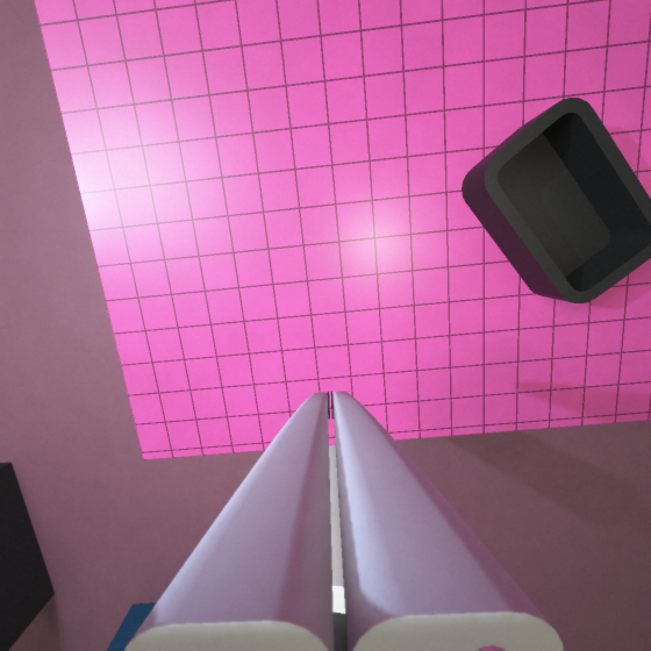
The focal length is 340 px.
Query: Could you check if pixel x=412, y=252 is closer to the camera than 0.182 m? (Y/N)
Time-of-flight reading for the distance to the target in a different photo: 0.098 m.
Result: N
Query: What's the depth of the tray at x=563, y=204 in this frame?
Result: 0.228 m
